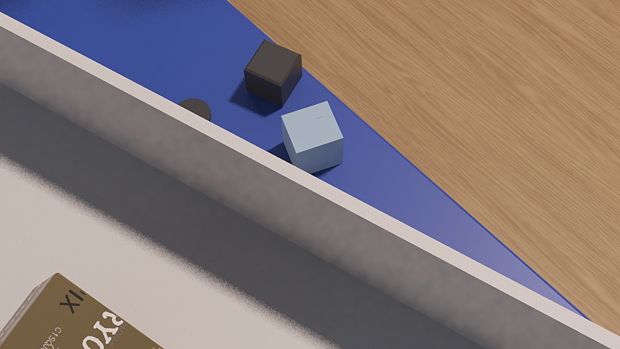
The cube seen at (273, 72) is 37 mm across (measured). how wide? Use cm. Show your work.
Physical span = 3.7 cm (given)
No estimate is needed, so the answer is 3.7 cm.
